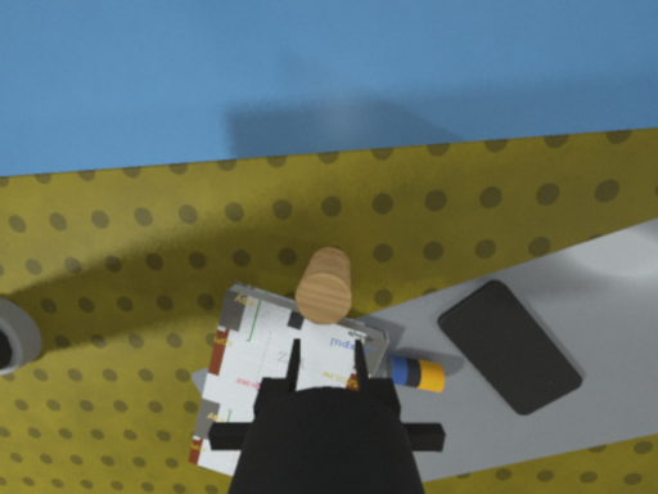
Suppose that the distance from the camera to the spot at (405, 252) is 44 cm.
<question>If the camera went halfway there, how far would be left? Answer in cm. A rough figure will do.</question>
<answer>22 cm</answer>
